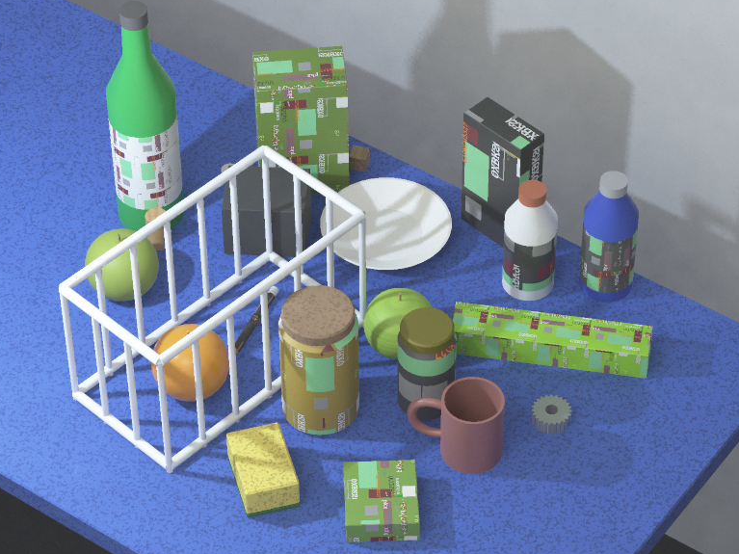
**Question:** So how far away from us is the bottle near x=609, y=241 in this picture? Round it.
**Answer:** Roughly 2.9 m from the viewpoint.

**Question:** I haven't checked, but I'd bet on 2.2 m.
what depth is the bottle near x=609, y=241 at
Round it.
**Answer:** The bottle near x=609, y=241 sits about 2.9 m away.

